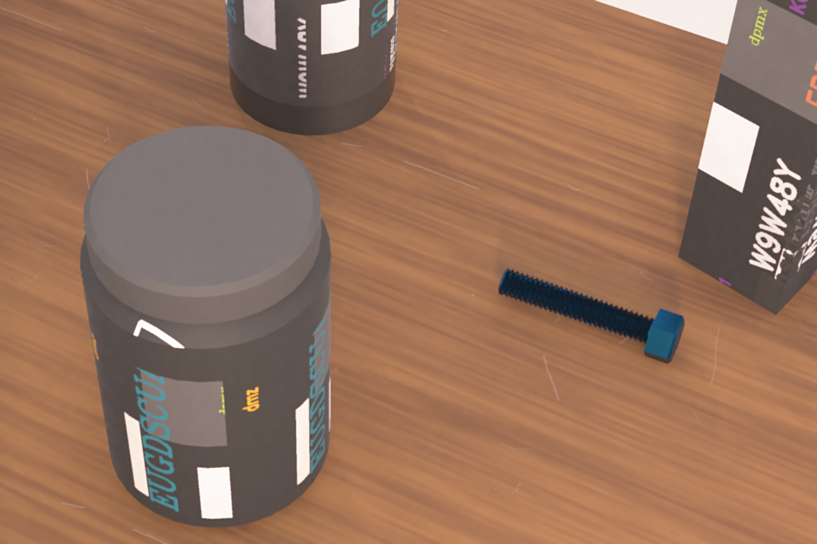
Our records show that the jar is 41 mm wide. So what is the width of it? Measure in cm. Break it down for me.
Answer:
True span = 4.1 cm (from the question)
So the width is 4.1 cm.
